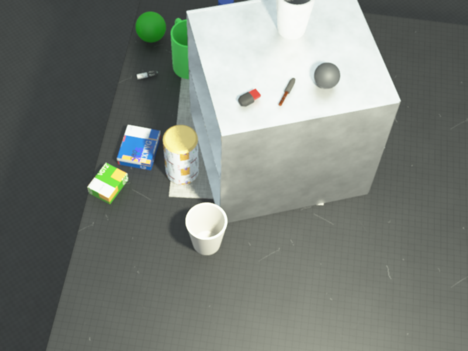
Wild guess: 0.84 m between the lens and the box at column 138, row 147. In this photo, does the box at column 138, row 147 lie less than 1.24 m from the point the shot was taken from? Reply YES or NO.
NO
